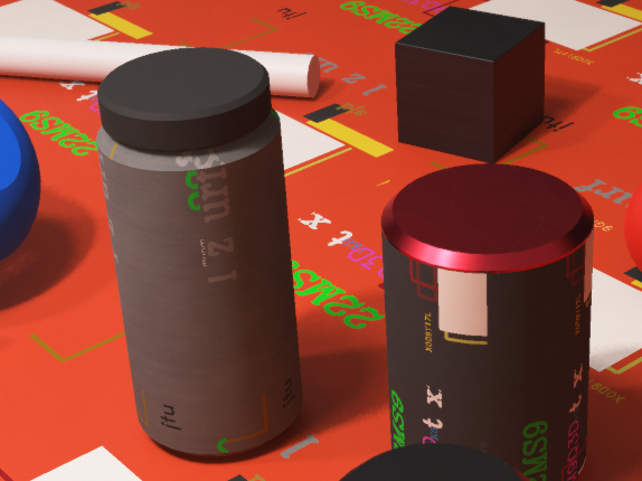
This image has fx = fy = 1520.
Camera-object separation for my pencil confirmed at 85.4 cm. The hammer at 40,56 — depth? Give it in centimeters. 91.5
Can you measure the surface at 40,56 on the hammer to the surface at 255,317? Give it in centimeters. 40.6
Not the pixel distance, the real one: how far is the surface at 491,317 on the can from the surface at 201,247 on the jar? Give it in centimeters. 10.7
